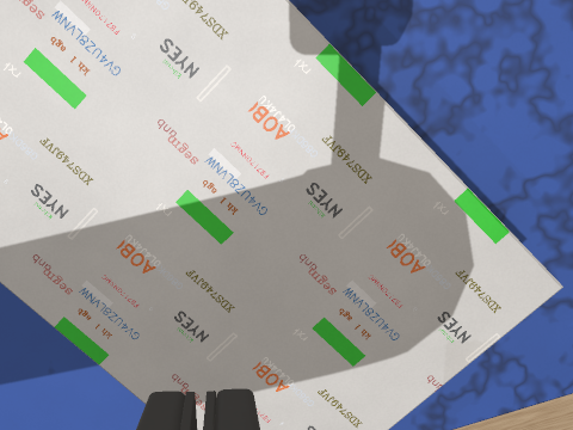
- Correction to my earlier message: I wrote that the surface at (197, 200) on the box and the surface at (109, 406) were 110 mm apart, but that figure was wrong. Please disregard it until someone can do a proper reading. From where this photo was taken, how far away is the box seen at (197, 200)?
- Approximately 199 mm.
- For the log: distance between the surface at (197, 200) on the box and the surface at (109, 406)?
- Roughly 133 mm in a straight line.
